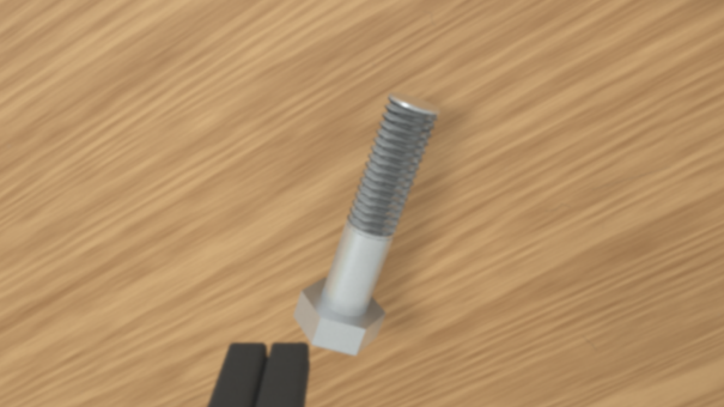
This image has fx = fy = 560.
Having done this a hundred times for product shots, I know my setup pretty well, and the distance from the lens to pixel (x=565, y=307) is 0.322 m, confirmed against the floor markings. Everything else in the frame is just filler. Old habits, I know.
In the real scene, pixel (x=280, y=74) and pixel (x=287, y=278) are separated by 0.112 m, point to point.
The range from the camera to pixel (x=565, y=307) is 0.322 m.
